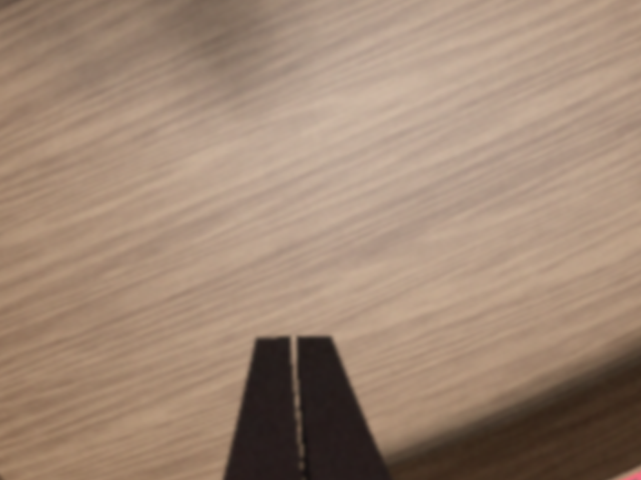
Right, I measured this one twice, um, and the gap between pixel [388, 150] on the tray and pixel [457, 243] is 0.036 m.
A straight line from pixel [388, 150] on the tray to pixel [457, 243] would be 0.036 m long.
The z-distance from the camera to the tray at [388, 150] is 0.209 m.
